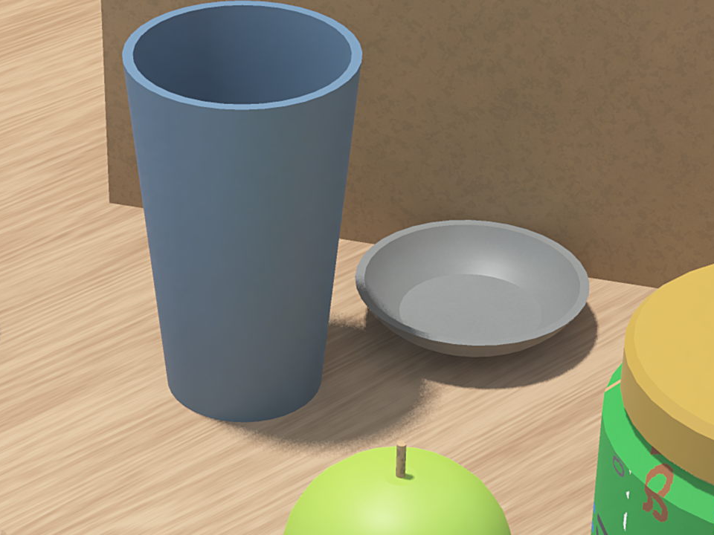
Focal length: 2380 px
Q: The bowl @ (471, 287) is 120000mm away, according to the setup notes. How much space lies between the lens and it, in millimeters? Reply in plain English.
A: Roughly 782mm. The 120000mm figure must have the wrong number or unit.
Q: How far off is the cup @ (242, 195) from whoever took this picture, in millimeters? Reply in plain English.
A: It's 671mm away.
